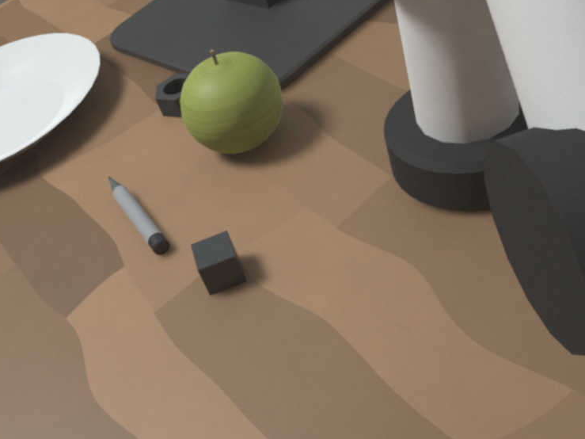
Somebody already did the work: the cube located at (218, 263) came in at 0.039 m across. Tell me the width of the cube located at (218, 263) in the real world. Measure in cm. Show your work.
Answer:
True size: about 3.9 cm (your figure)
So the width is 3.9 cm.
